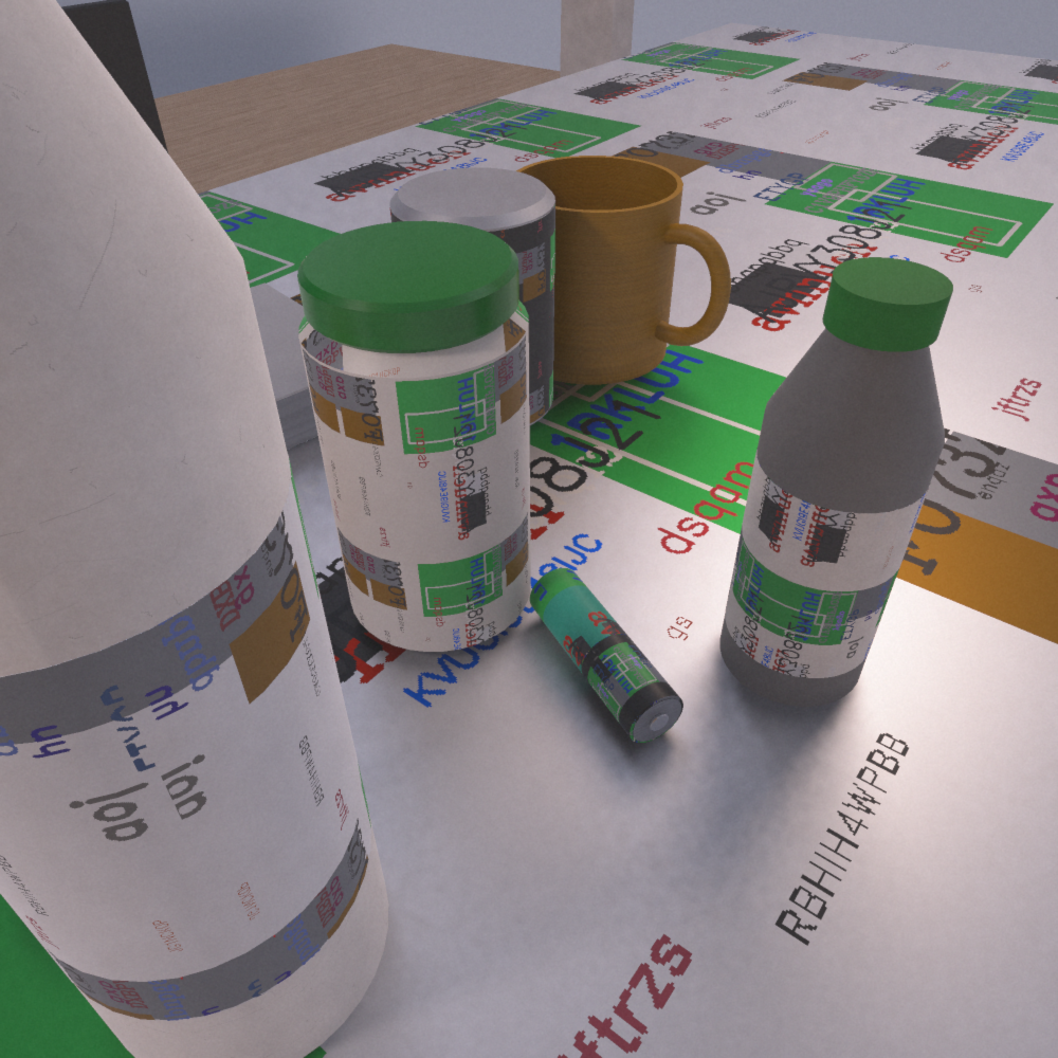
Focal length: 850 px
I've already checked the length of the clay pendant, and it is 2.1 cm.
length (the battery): 7.2 cm
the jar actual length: 14.5 cm
